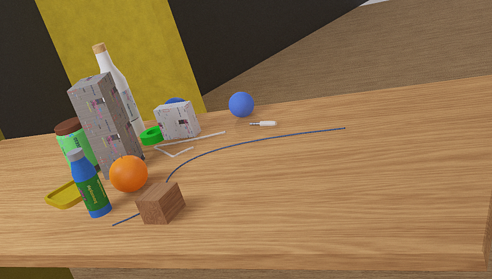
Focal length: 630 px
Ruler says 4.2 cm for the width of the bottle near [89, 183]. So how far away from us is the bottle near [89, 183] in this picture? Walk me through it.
Actual size ≈ 4.2 cm (your figure)
Edge pixels: (77, 187), (98, 177)
Apparent size = √((98 - 77)² + (187 - 177)²) = 23 px
Depth = focal length × actual size / apparent size = 630 × 4.2 / 23 = 115.0 cm
